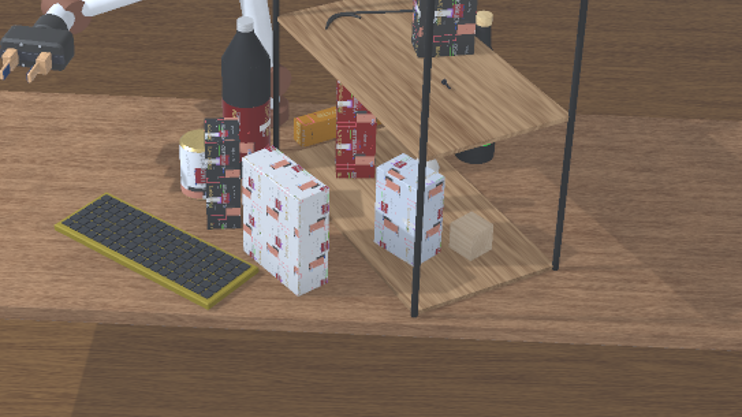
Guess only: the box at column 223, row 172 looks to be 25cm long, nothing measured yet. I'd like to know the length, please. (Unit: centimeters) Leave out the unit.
20

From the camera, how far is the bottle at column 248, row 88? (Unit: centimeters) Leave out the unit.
286

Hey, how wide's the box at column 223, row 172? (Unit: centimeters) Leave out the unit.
6

